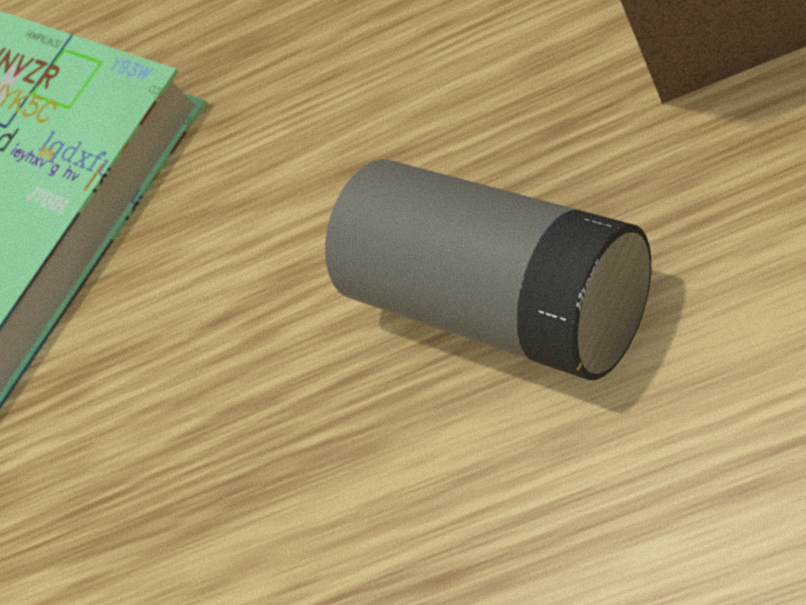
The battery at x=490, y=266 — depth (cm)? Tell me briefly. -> About 19.4 centimetres.
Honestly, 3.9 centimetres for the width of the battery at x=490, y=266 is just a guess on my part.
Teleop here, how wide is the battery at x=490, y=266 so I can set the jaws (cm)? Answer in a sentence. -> I'd estimate 2.5 centimetres.
